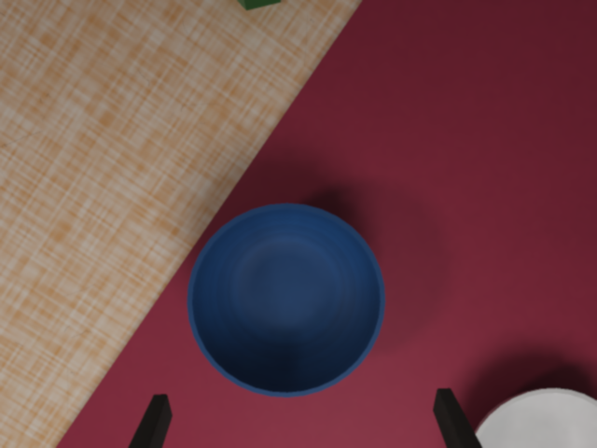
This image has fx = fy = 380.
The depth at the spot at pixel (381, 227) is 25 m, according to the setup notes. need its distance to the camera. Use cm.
Roughly 24.9 cm. The 25 m figure must have the wrong number or unit.
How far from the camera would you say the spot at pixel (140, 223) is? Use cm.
Roughly 24.5 cm.
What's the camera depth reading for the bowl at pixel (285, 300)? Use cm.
Approximately 24.7 cm.
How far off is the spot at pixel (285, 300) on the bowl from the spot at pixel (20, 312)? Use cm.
Roughly 17.4 cm in a straight line.
